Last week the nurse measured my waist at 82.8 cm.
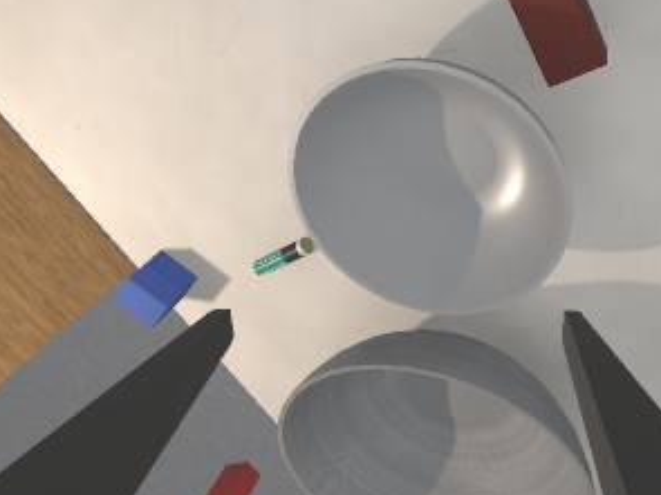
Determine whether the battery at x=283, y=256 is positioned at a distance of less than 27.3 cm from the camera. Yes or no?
no

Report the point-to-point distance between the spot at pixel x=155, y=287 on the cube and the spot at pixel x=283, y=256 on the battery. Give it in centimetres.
I get 9.4 cm.

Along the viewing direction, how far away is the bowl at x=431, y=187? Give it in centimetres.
27.9 cm or so.

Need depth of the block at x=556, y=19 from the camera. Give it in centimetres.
I'd estimate 18.3 cm.

